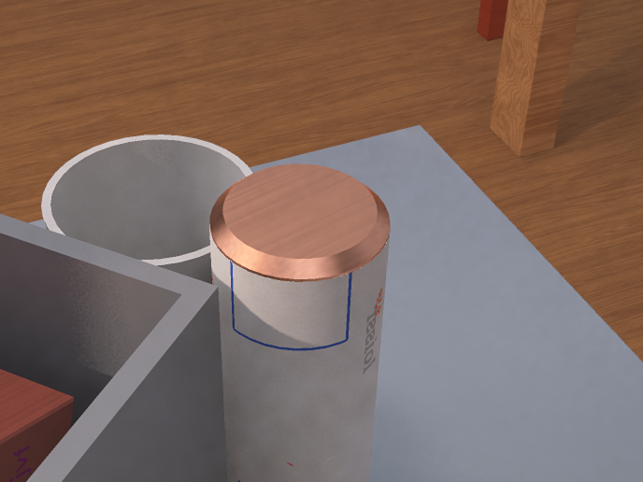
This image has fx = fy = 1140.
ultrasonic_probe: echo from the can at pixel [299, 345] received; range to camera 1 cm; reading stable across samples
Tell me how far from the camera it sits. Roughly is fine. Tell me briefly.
1 cm can't be right. It looks like about 33 cm.
